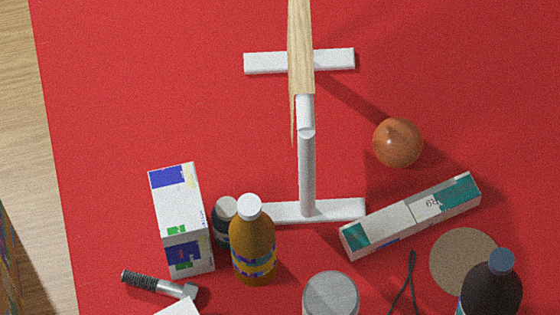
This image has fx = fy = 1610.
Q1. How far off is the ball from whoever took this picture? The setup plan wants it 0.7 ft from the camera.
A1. 7.3 ft

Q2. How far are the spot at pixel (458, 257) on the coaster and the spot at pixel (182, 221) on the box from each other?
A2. 1.3 ft

